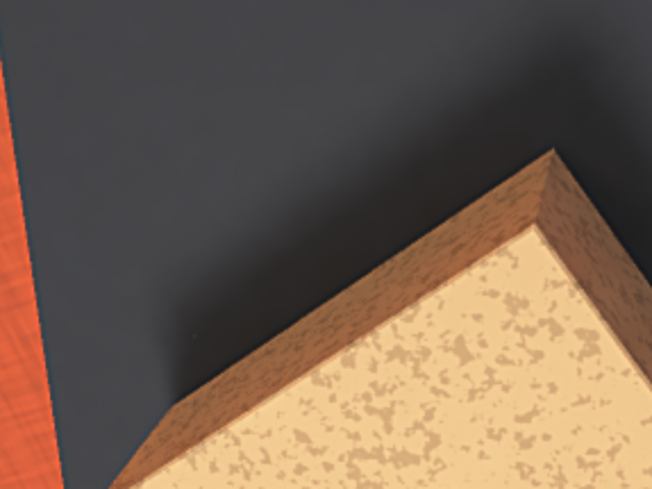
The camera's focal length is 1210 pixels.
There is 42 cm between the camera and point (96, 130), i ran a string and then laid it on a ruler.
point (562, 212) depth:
35 cm.
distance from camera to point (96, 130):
42 cm.
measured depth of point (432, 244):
38 cm.
